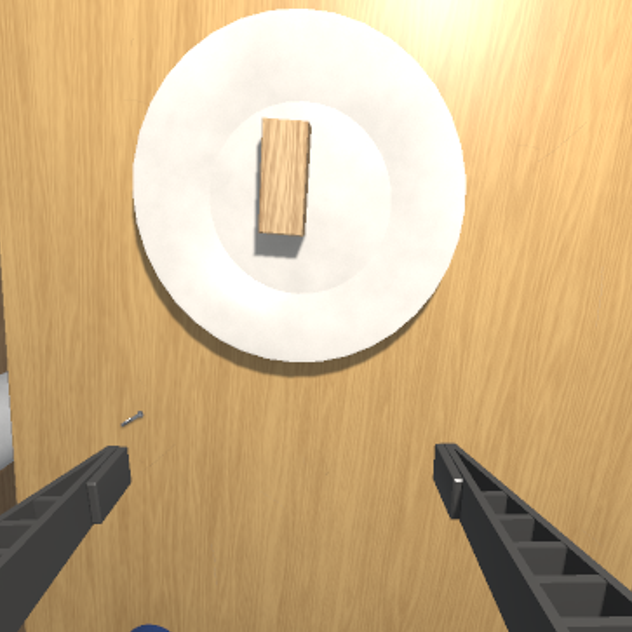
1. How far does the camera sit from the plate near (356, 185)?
368mm
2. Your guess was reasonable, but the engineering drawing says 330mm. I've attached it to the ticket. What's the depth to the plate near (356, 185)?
330mm
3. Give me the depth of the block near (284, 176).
311mm
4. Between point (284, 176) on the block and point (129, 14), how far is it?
130mm
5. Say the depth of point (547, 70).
315mm
